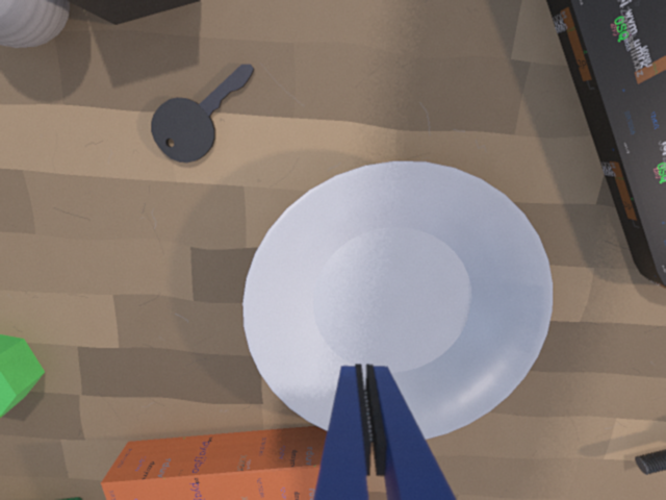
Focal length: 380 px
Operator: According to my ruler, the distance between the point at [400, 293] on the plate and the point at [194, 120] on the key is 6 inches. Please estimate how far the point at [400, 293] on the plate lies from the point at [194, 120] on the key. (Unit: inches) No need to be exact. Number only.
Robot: 6
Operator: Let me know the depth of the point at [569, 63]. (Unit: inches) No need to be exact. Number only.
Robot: 8
